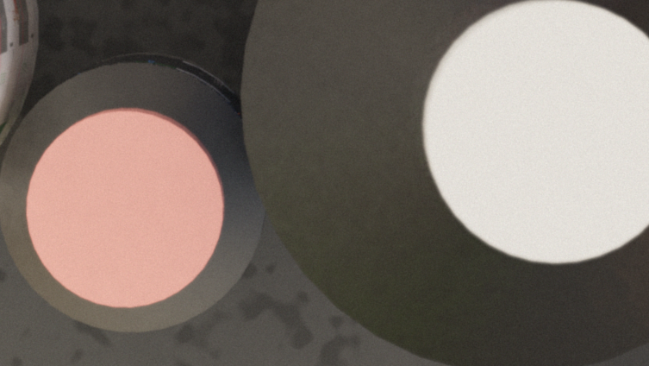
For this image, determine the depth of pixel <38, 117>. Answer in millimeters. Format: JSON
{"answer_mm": 834}

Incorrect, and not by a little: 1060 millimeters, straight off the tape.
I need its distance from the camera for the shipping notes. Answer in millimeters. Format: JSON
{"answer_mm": 1060}

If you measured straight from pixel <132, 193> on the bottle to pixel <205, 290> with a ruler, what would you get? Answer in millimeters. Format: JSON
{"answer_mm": 40}

